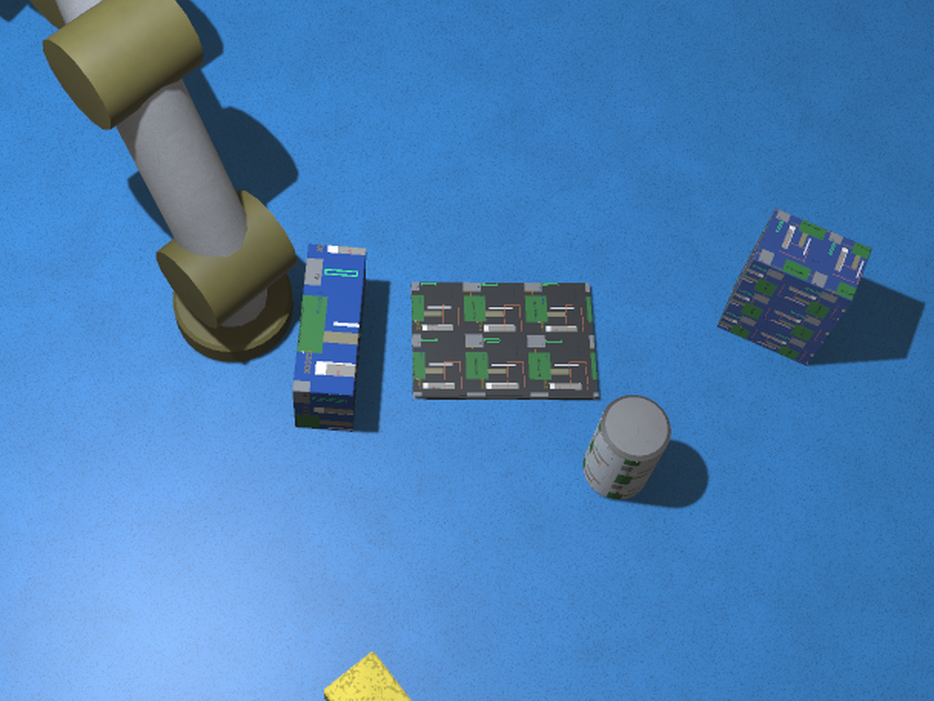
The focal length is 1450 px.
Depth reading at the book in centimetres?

151

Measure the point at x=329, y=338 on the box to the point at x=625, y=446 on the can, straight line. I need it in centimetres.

30

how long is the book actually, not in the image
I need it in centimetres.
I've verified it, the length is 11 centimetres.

11

